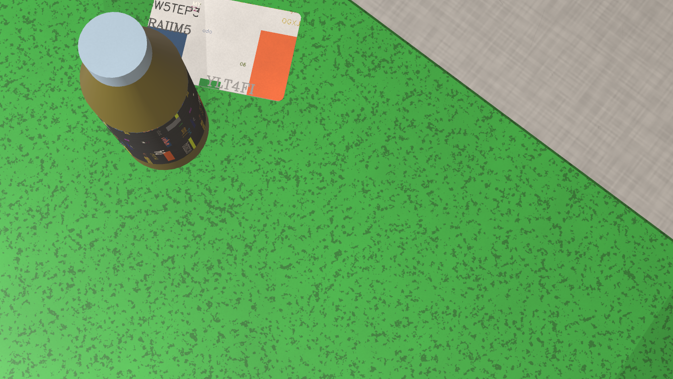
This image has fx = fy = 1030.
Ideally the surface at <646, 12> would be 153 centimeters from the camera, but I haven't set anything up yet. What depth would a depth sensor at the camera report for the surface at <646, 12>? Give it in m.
1.296 m

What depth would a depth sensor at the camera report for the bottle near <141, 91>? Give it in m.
0.466 m

